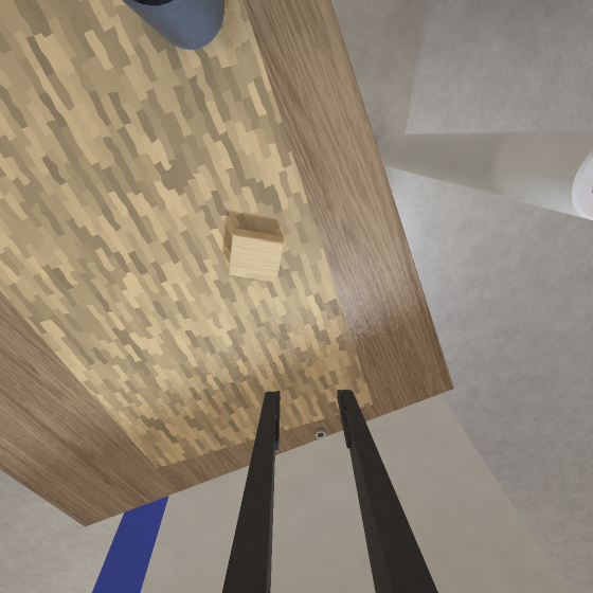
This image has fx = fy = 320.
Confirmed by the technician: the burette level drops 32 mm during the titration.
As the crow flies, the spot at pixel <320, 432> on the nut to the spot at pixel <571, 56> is 1247 mm.
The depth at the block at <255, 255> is 334 mm.
